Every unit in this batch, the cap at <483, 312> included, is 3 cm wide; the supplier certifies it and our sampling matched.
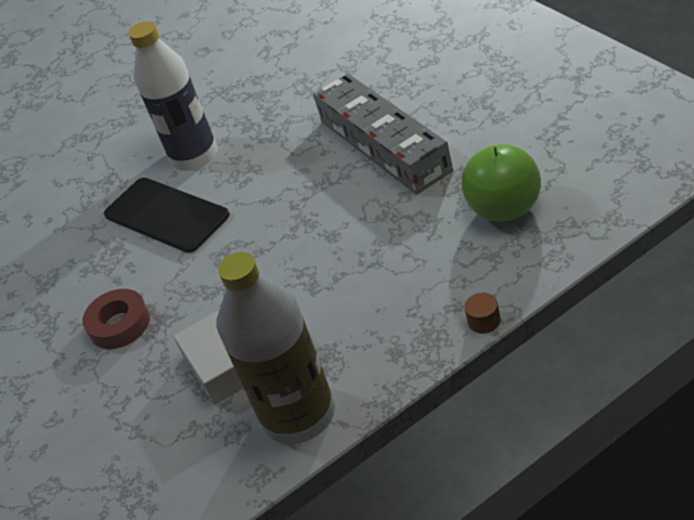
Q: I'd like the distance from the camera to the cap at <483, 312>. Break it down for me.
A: Actual span = 3.0 cm (your figure)
Edges: (466, 316), (498, 309)
Span in the image = sqrt((498 - 466)^2 + (316 - 309)^2) = 33 px
Focal length ≈ 1150 px
Distance from the camera = focal length * actual span / span in the image = 1150 * 3.0 / 33 = 104.5 cm
